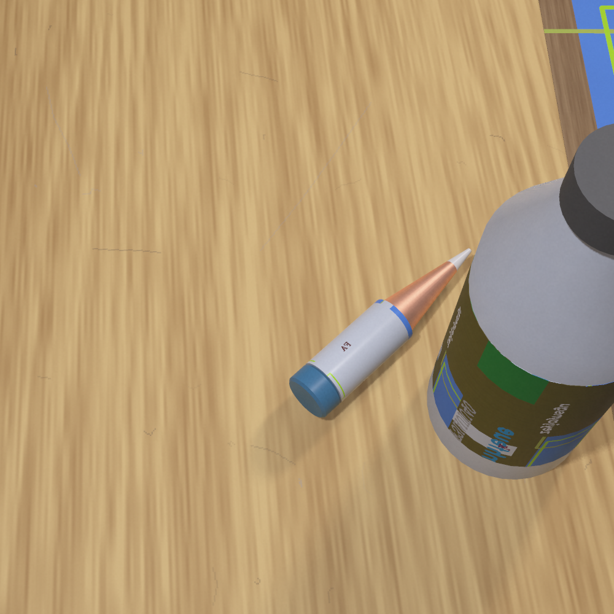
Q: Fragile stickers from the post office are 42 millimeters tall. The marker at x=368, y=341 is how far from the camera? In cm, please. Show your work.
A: Actual size: about 1.8 cm
Edges: (368, 308), (402, 344)
Apparent size = sqrt((402 - 368)^2 + (344 - 308)^2) = 50 px
Focal length: about 950 px
Distance from the camera = focal length * actual size / apparent size = 950 * 1.8 / 50 = 34.2 cm
